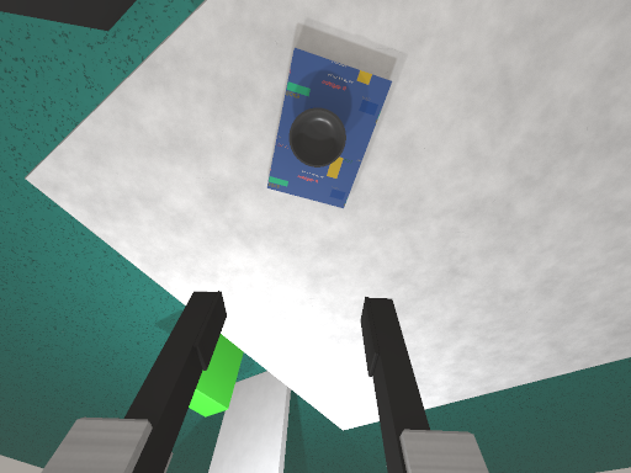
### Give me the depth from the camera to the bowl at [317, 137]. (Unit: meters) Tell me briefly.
About 0.371 m from the camera.

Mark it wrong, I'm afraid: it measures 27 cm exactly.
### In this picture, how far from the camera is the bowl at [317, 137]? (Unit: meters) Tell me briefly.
Depth: 0.27 m.

